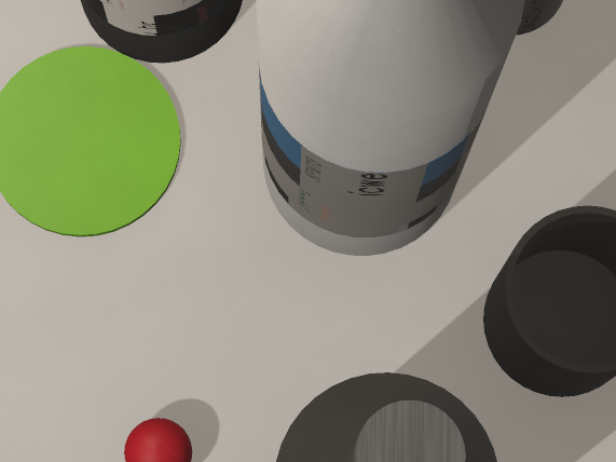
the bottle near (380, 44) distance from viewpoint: 0.567 meters.
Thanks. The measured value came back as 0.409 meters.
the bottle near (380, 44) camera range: 0.409 meters.
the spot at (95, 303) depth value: 0.585 meters.
